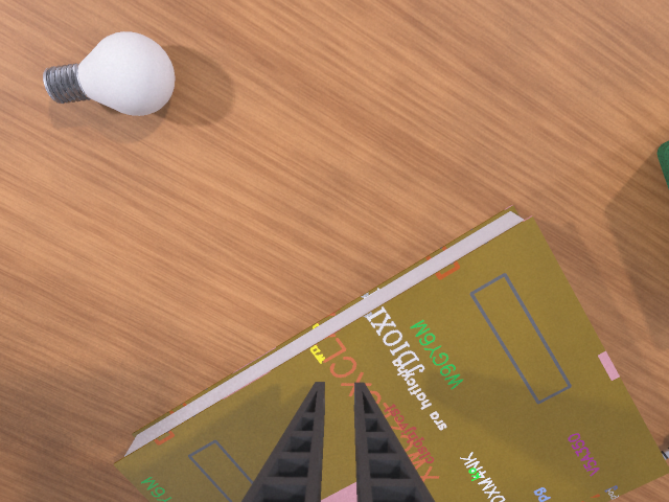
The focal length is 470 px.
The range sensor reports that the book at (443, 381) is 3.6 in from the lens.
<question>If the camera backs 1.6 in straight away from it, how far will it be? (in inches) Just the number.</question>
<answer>5.2</answer>
